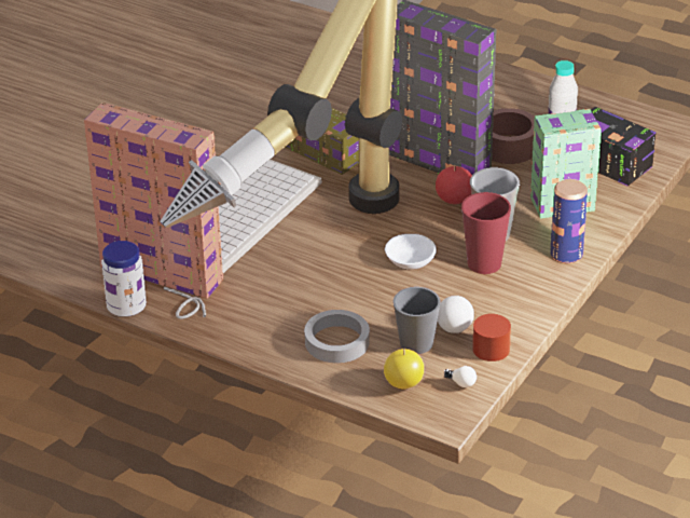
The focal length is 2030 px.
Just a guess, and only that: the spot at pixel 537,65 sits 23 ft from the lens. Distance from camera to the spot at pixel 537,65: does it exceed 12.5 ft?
Yes.
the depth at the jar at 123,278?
10.2 ft.
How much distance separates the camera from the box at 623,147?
11.1 ft.
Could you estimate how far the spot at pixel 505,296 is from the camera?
10.4 ft.
